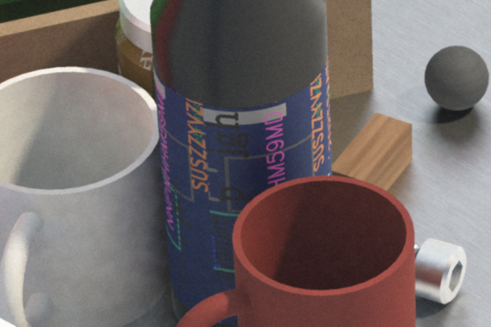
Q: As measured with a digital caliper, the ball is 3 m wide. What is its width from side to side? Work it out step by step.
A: 3 m can't be right, so I'll go by the picture.
Distance from the camera ≈ 136.1 cm
Opposite edges: (424, 77), (488, 77)
Size in pixels = 488 - 424 = 64 px
Focal length ≈ 3050 px
Actual size = distance from the camera · size in pixels / focal length = 136.1 · 64 / 3050 = 2.9 cm
